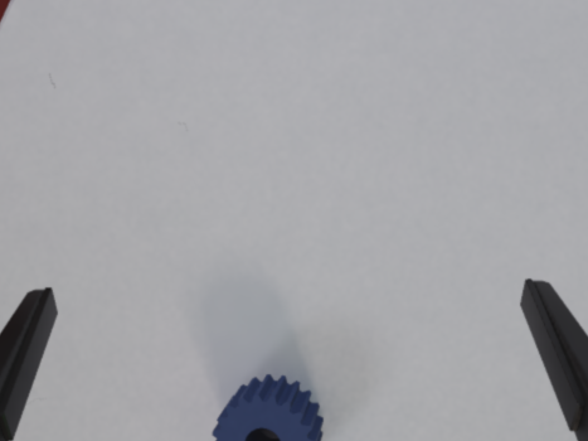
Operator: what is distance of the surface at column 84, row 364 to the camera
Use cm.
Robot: Depth: 22.3 cm.
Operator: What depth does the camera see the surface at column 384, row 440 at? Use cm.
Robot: Depth: 21.1 cm.
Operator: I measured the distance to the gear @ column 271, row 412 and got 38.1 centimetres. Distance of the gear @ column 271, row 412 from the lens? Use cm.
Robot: The stated value is 38.1 cm.
